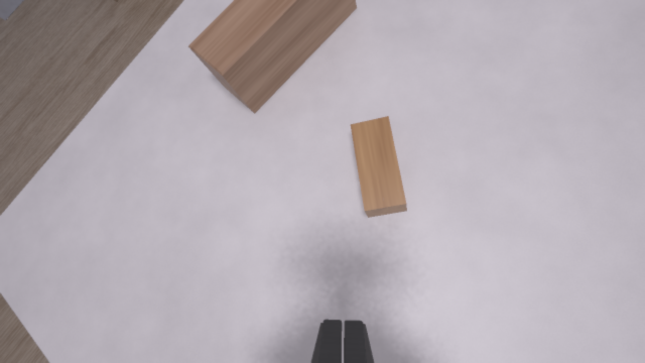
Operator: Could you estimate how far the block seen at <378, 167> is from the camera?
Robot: 25.4 cm.
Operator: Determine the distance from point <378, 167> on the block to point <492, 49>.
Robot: 13.6 cm.
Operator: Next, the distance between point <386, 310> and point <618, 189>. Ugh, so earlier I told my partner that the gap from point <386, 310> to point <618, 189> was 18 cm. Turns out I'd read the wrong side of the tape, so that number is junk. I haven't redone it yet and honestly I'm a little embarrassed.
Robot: 17 cm.
